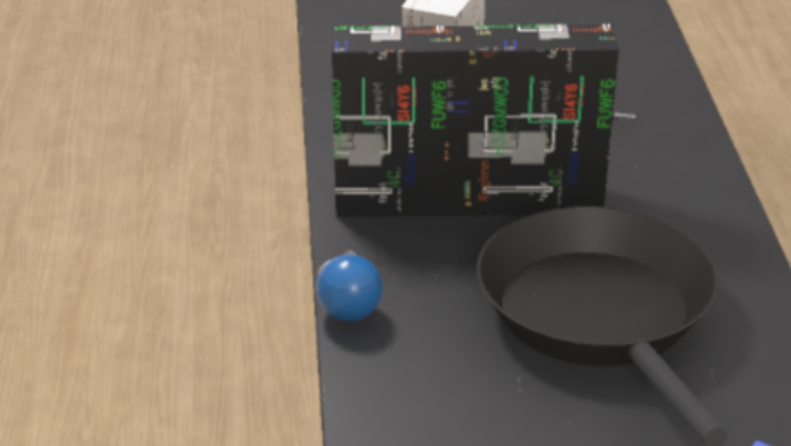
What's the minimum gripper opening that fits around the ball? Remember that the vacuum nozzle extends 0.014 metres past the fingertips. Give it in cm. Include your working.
Depth ≈ 163.4 cm
Edges: (316, 287), (380, 287)
Apparent span = 380 − 316 = 64 px
Focal length ≈ 1640 px
True span = depth × apparent span ÷ focal length = 163.4 × 64 ÷ 1640 = 6.4 cm
